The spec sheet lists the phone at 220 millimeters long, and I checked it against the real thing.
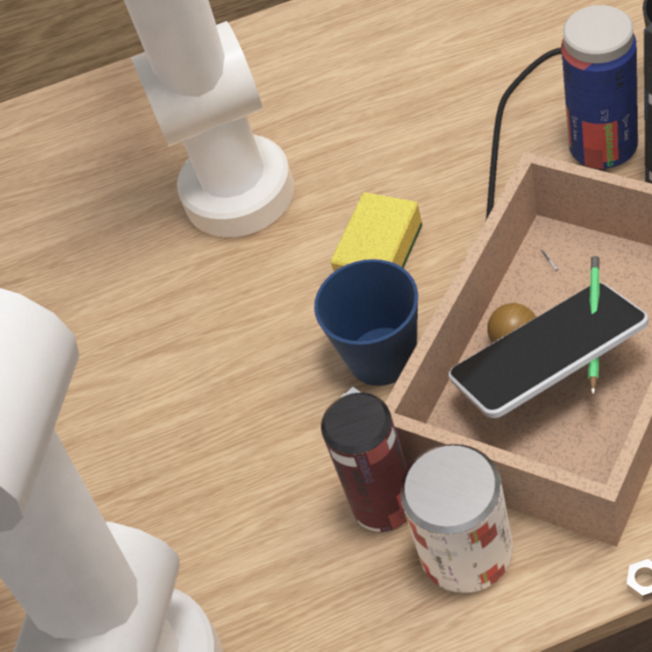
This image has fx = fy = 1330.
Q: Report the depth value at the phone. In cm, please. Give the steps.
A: Actual span = 22.0 cm (given)
Edges: (467, 397), (628, 300)
Apparent span = √((628 − 467)² + (397 − 300)²) = 188 px
Distance = focal length × actual span ÷ apparent span = 1330 × 22.0 ÷ 188 = 155.6 cm
